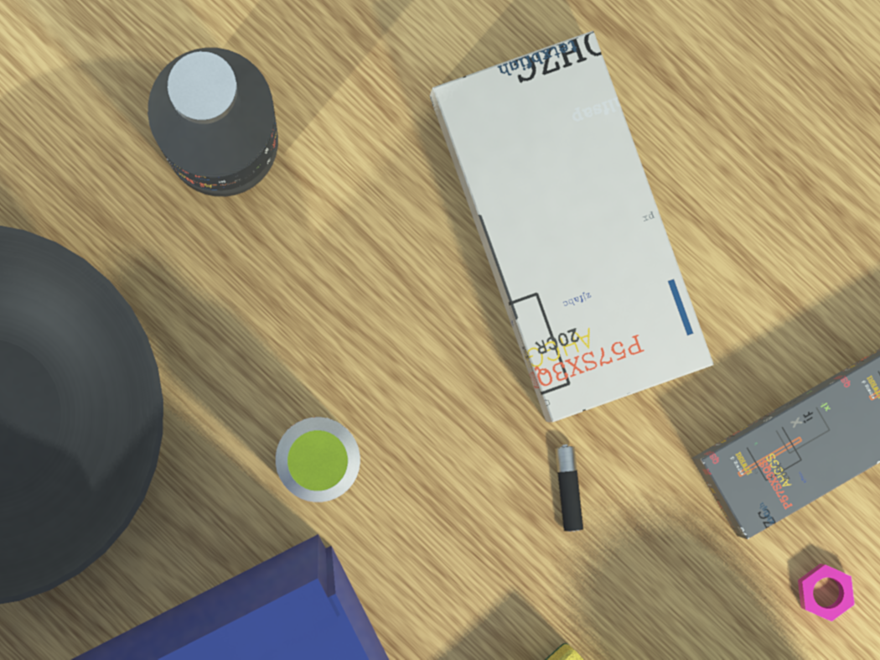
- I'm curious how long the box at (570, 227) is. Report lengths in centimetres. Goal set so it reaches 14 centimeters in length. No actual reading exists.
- About 18 centimeters
